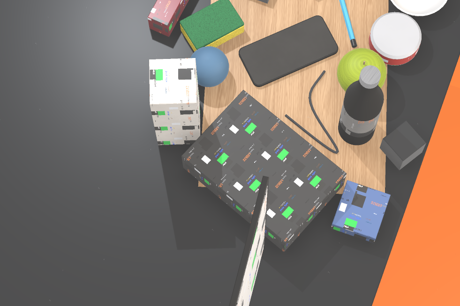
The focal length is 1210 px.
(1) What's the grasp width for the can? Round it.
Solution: around 0.1 metres
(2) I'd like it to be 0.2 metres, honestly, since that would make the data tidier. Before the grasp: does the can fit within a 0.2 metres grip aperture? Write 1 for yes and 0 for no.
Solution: 1
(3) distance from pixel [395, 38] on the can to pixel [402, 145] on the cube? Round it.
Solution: around 0.2 metres
